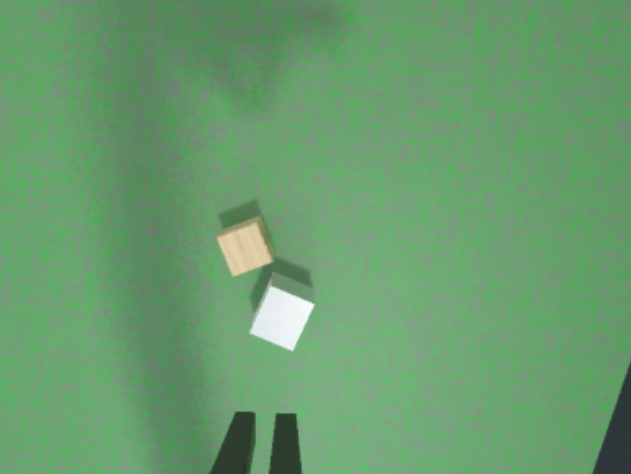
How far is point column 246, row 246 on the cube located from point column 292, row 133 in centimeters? Somewhere around 8.2 centimeters.
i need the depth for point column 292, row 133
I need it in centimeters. Roughly 33.2 centimeters from the viewpoint.
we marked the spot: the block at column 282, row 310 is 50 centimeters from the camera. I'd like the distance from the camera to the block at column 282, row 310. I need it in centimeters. I'll go with the given 50 centimeters.
